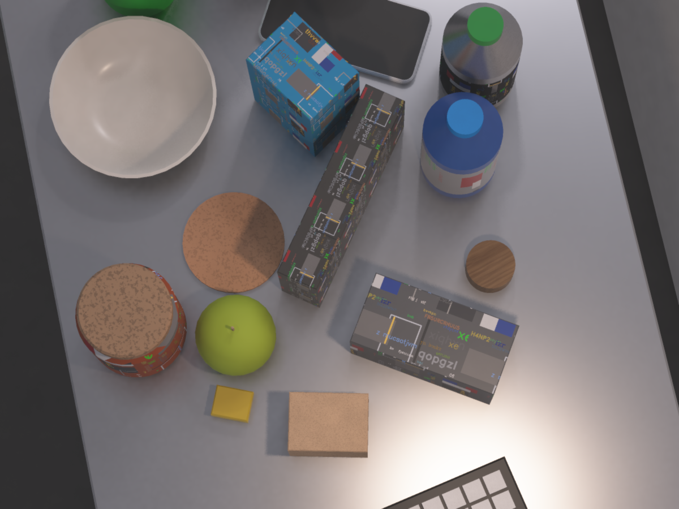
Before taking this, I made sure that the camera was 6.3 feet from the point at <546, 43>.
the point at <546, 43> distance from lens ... 6.3 feet
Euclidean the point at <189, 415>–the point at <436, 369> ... 0.8 feet
